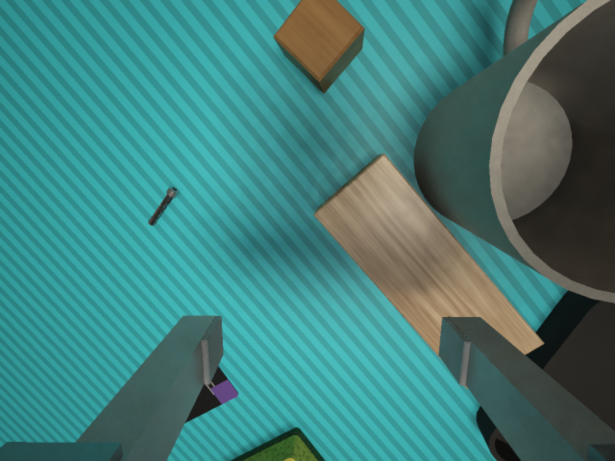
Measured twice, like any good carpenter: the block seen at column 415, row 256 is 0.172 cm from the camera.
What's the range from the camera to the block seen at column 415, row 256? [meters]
It looks closer to 0.172 meters, so I'd double-check that 0.172 cm.

